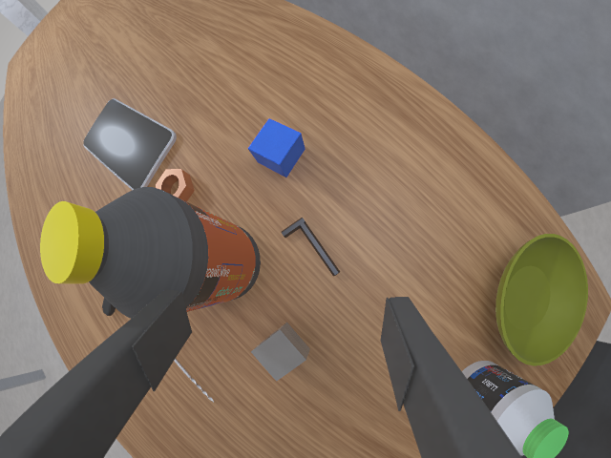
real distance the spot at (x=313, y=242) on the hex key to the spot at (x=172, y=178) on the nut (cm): 15
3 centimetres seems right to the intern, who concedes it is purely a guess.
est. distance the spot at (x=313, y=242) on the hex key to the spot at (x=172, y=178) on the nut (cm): 15
